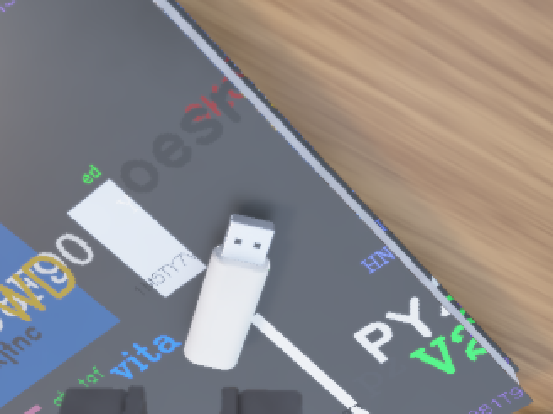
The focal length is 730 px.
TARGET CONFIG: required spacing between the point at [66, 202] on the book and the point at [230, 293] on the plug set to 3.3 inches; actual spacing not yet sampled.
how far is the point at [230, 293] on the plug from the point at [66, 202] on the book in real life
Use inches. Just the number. 2
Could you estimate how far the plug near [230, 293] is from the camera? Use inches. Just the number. 8
